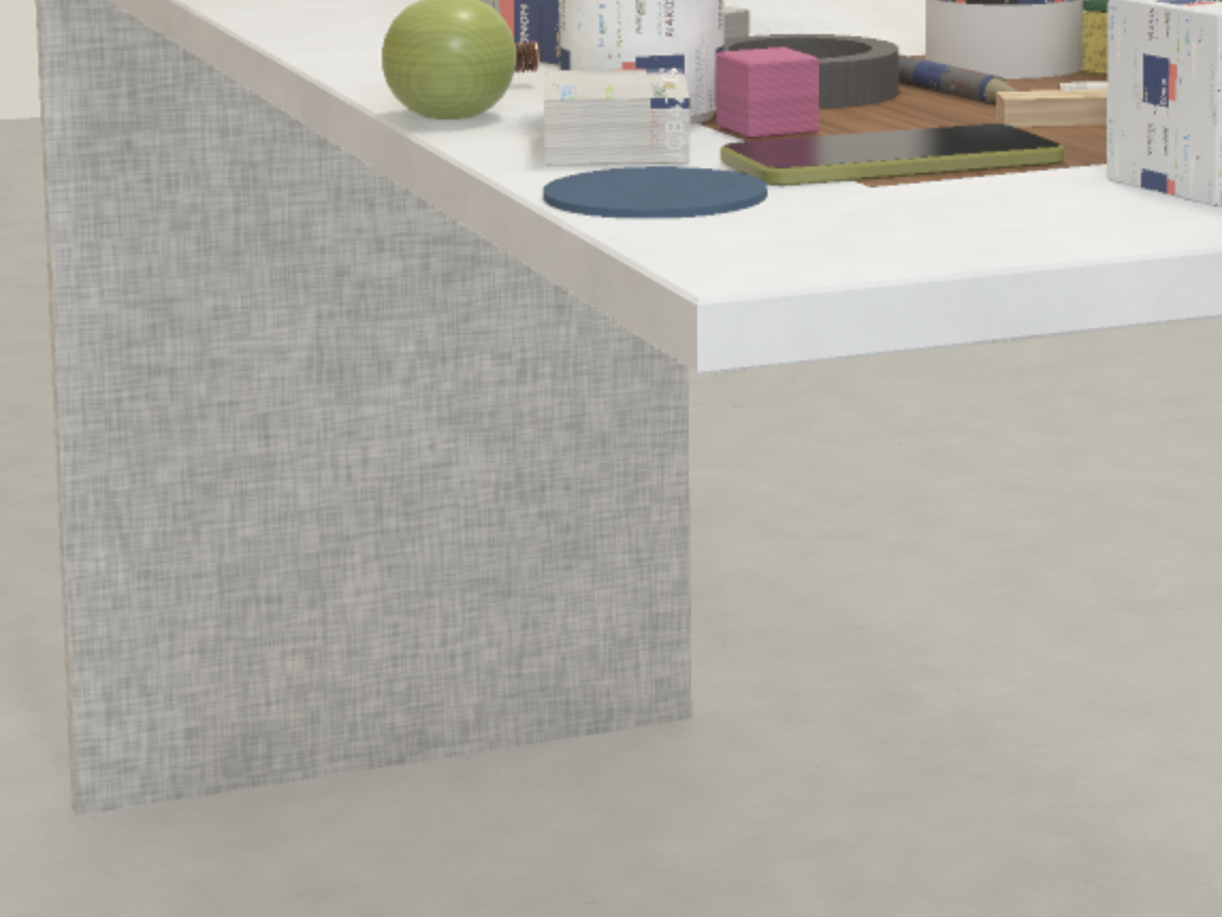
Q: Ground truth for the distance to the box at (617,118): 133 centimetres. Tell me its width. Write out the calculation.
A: Depth ≈ 133.0 cm (from the question)
Edges: (544, 118), (687, 115)
Apparent size = sqrt((687 - 544)^2 + (118 - 115)^2) = 143 px
Focal length ≈ 3100 px
True size = depth * apparent size / focal length = 133.0 * 143 / 3100 = 6.1 cm
